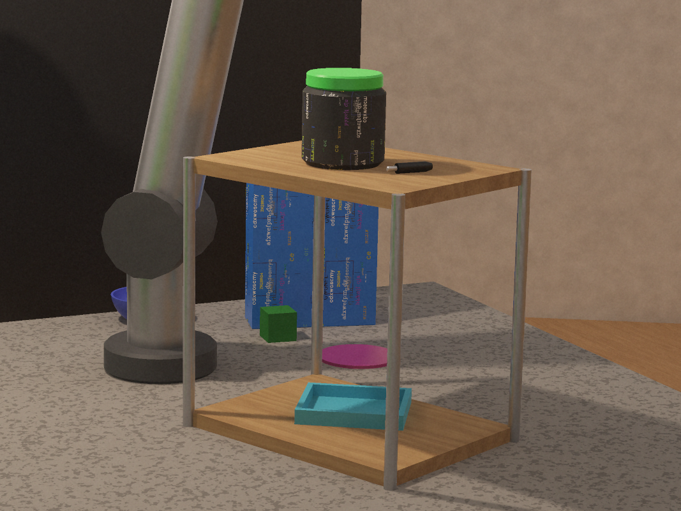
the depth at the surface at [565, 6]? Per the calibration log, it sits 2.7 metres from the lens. 2.7 metres
